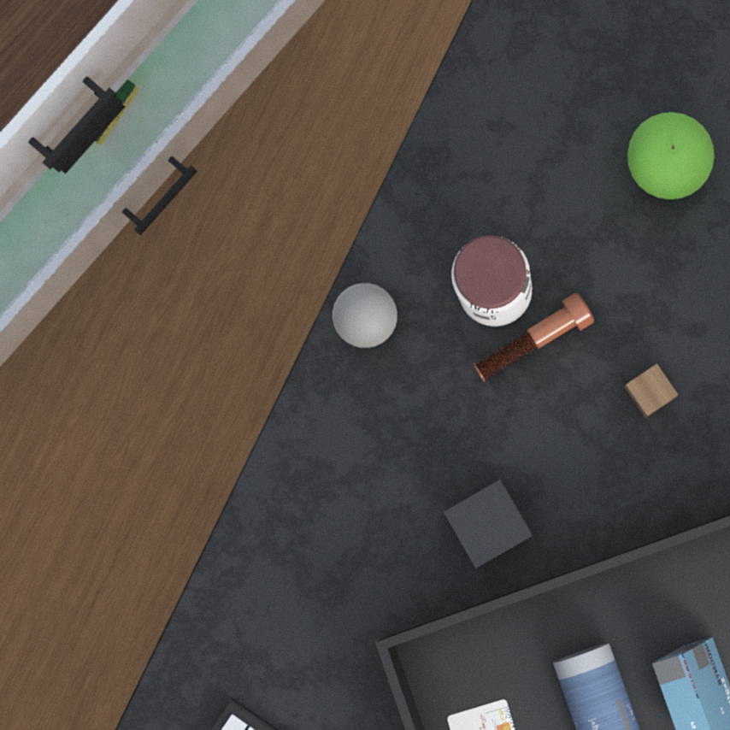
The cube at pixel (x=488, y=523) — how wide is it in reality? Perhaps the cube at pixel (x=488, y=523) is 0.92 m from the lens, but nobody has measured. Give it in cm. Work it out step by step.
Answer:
Distance ≈ 168.1 cm
Opposite edges: (460, 539), (516, 507)
Apparent span = √((516 - 460)² + (539 - 507)²) = 64 px
Focal length ≈ 1960 px
Physical span = distance · apparent span / focal length = 168.1 · 64 / 1960 = 5.5 cm
